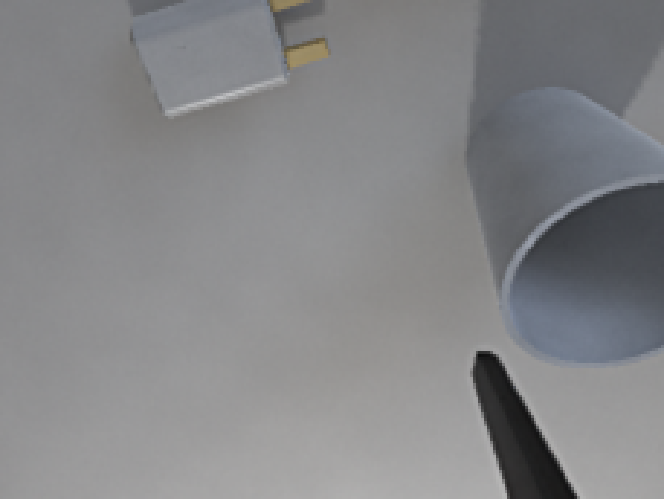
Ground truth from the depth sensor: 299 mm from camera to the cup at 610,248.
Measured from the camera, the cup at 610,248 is 299 mm away.
